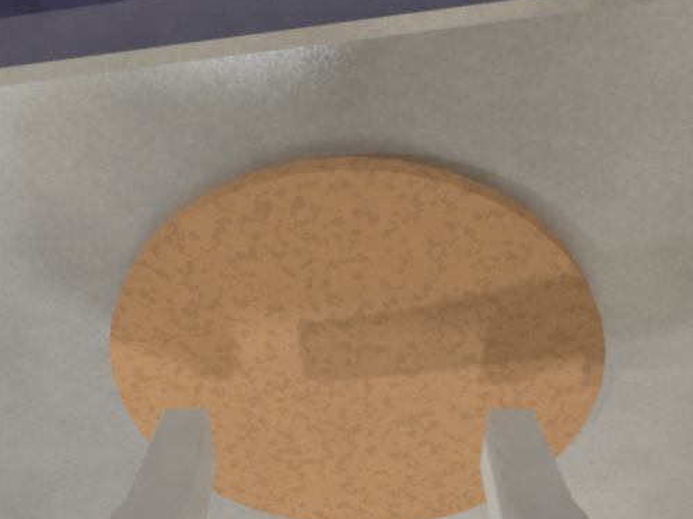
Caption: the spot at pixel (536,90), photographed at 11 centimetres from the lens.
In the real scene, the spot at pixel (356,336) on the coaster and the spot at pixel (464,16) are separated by 6 centimetres, point to point.
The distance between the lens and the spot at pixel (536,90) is 11 centimetres.
